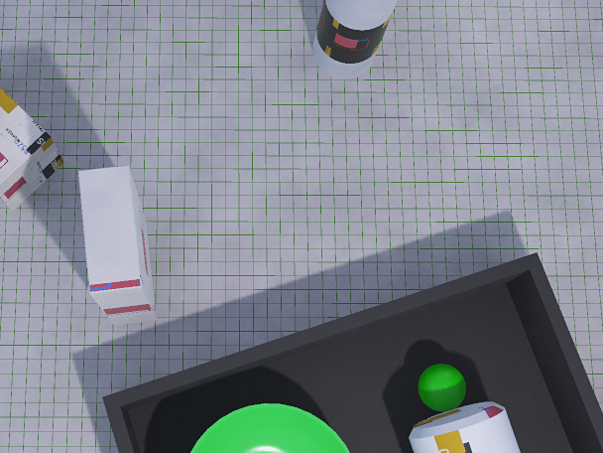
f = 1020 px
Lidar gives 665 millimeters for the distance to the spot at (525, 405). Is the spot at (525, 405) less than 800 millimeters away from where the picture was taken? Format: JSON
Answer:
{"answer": true}
